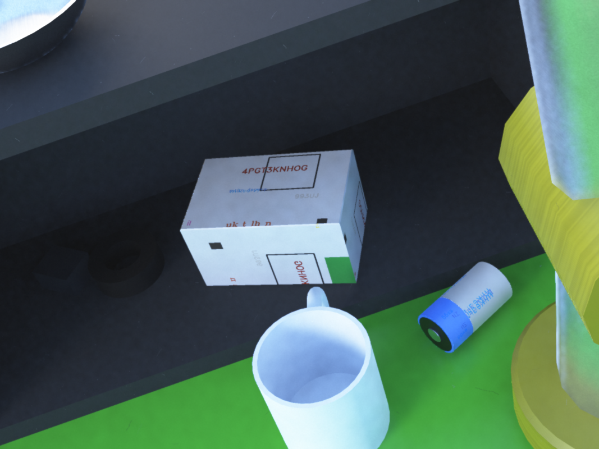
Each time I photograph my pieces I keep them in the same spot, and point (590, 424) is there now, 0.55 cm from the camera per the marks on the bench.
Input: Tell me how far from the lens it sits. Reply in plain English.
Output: Roughly 47 cm. The 0.55 cm figure must have the wrong number or unit.
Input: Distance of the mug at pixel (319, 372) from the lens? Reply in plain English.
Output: Roughly 56.8 cm from the viewpoint.
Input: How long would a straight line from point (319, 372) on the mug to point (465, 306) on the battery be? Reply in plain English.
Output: Approximately 11 cm.
